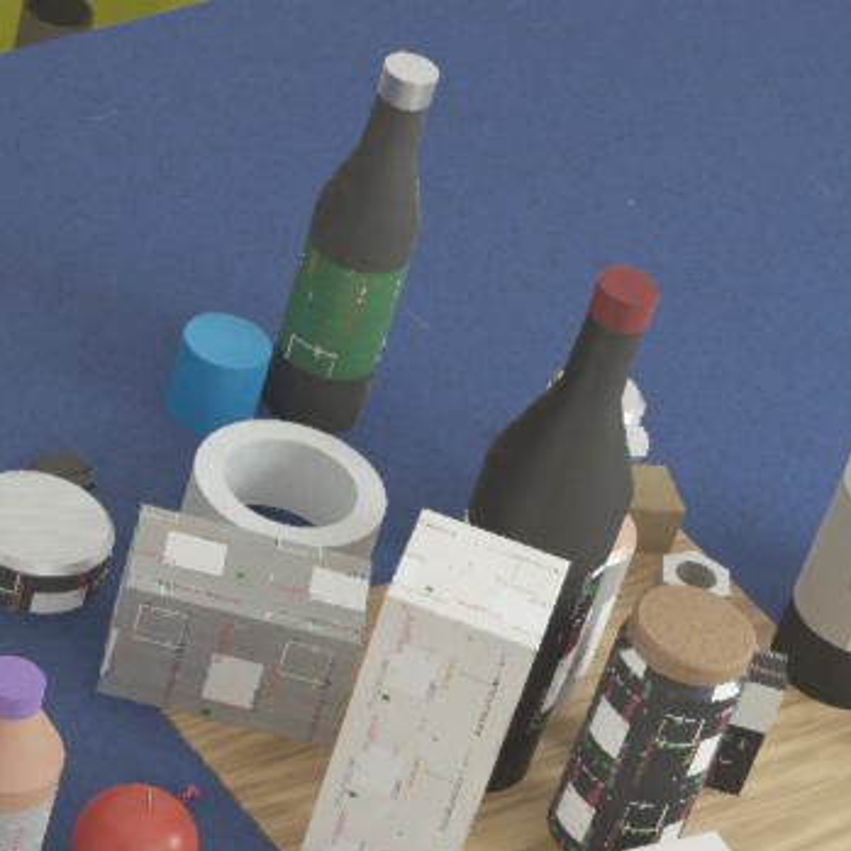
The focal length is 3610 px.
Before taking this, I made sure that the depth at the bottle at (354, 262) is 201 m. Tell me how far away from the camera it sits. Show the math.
201 m can't be right, so I'll go by the picture.
Real size ≈ 5.7 cm
Opposite edges: (311, 226), (408, 256)
Size in pixels = √((408 - 311)² + (256 - 226)²) = 102 px
Distance = focal length · real size / size in pixels = 3610 · 5.7 / 102 = 201.7 cm
